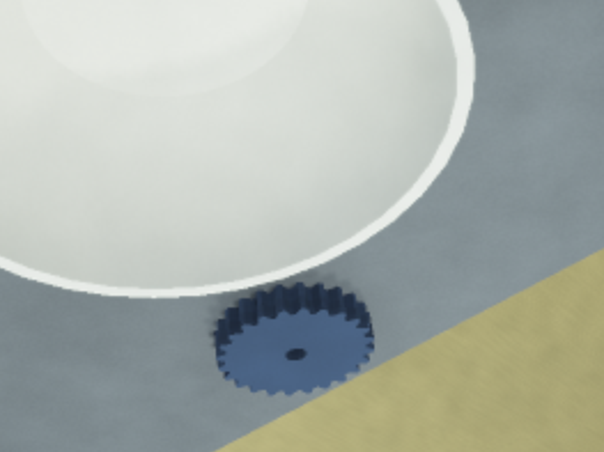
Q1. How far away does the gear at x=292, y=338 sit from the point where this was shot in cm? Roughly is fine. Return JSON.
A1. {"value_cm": 31}

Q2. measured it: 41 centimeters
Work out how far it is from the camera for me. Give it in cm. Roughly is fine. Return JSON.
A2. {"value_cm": 41}

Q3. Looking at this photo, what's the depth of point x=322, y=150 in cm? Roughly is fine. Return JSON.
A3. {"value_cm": 31}

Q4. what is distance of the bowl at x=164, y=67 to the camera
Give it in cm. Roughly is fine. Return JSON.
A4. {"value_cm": 31}

